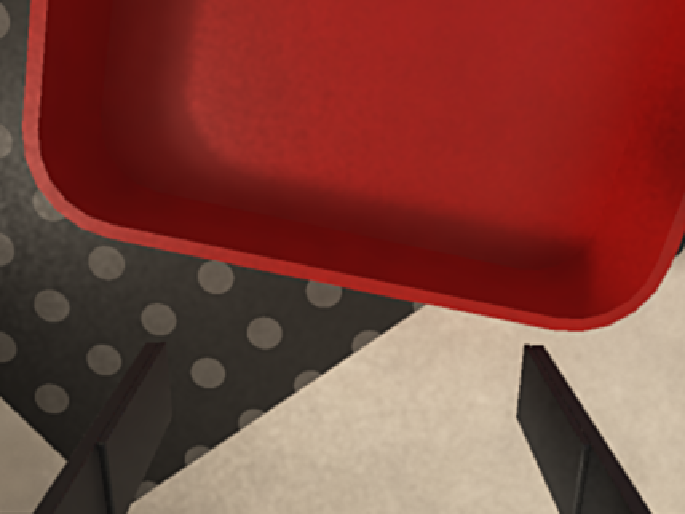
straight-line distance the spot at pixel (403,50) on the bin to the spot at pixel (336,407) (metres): 0.221
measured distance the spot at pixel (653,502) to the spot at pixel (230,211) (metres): 0.336
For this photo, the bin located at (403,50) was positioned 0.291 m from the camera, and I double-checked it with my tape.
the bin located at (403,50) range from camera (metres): 0.291
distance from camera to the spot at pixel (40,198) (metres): 0.325
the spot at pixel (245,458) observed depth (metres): 0.384
